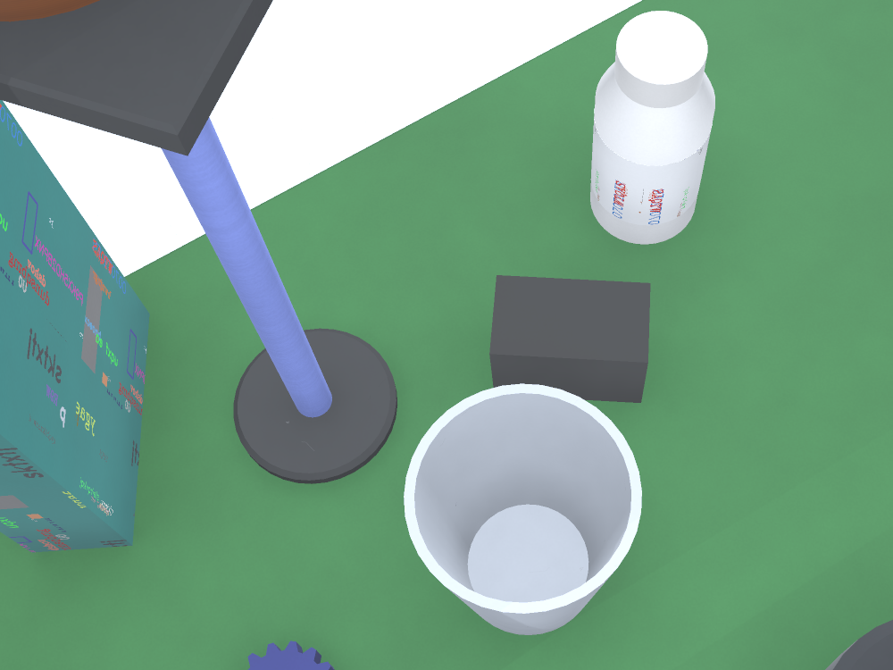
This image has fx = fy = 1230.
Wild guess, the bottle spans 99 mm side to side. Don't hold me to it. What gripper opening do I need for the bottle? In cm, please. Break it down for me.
Distance ≈ 42.4 cm
Edge pixels: (594, 122), (710, 131)
Span in pixels = √((710 − 594)² + (131 − 122)²) = 116 px
Real span = distance × span in pixels ÷ focal length = 42.4 × 116 ÷ 1230 = 4.0 cm
